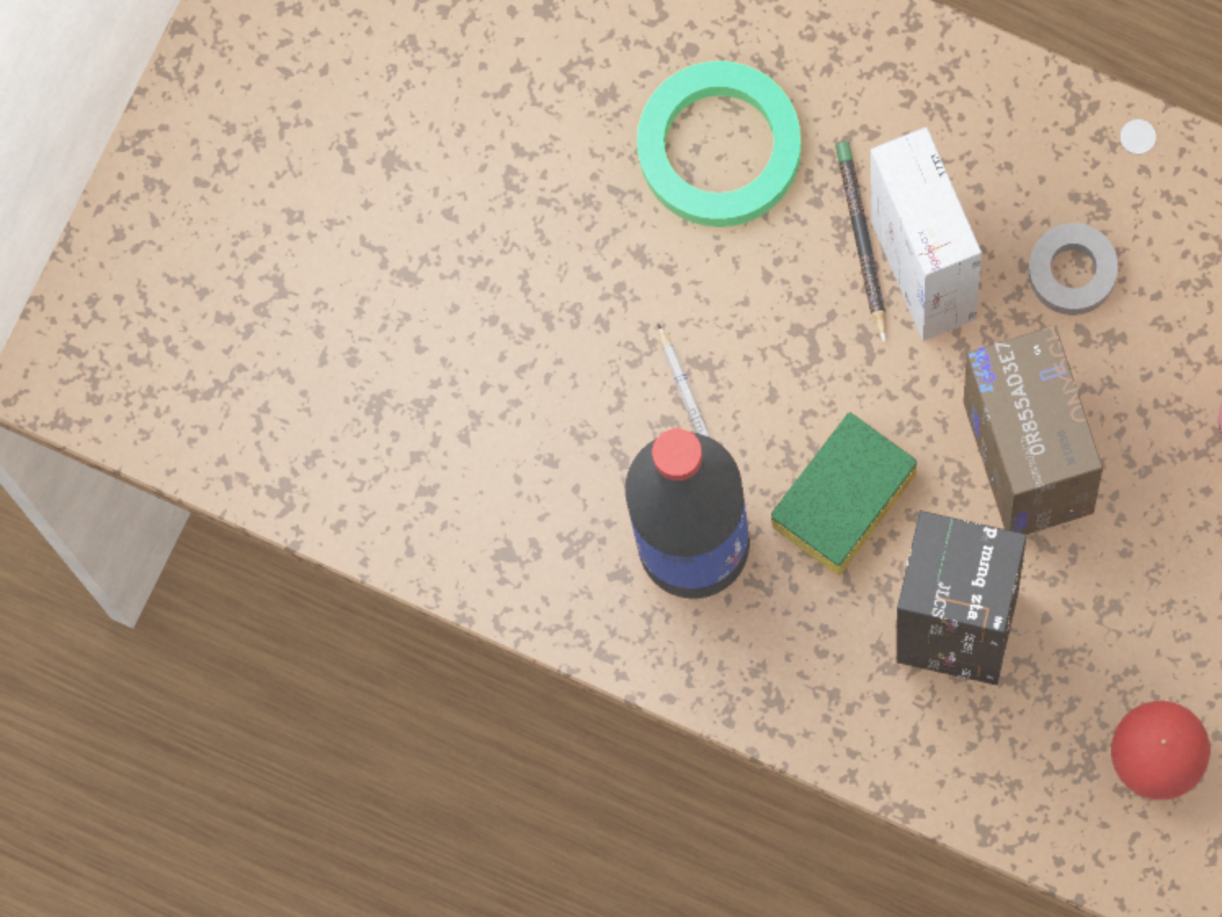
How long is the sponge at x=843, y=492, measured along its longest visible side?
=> ~0.3 feet
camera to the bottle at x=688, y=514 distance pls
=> ~10.8 feet
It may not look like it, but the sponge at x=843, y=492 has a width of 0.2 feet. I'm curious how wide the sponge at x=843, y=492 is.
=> 0.2 feet
